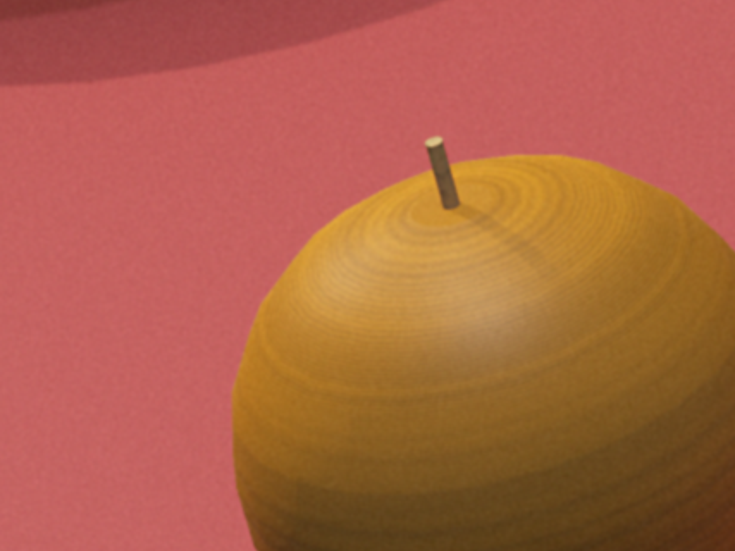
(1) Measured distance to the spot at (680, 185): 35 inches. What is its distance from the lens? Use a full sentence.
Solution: The spot at (680, 185) is at a depth of 35 inches.
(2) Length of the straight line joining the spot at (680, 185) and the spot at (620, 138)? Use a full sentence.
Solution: A straight line from the spot at (680, 185) to the spot at (620, 138) would be 0.6 inches long.
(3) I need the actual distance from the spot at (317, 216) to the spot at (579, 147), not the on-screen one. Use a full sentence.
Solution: The Euclidean distance from the spot at (317, 216) to the spot at (579, 147) measures 1.2 inches.
